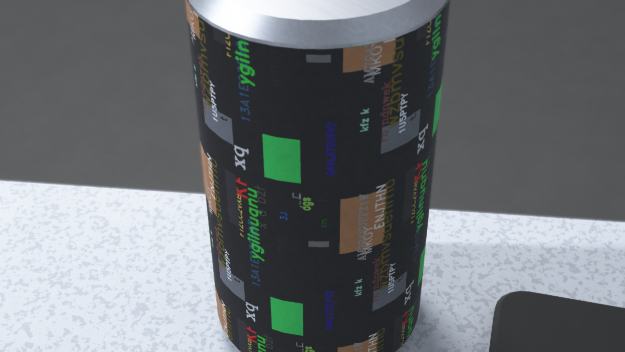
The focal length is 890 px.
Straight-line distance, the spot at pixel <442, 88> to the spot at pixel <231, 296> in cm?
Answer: The distance is about 130.8 cm.
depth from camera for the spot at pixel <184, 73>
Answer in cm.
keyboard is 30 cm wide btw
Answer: Approximately 157.3 cm.
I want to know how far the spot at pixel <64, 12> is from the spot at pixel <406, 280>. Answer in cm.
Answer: 162.4 cm or so.
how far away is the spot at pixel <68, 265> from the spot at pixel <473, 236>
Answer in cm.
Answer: That's roughly 14.5 cm.
